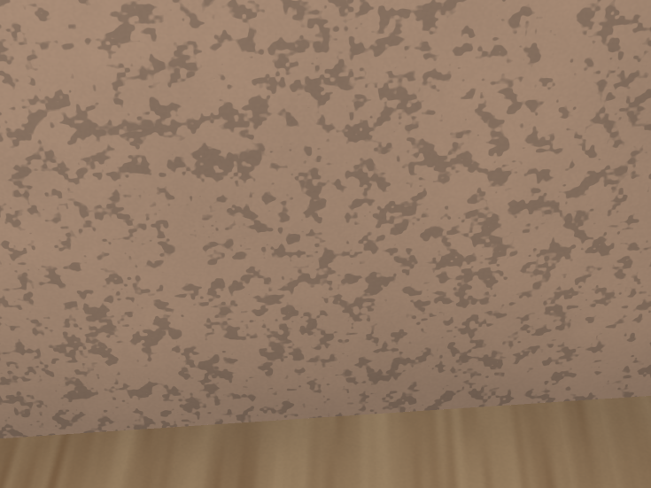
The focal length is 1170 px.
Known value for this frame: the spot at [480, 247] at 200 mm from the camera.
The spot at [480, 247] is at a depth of 200 mm.
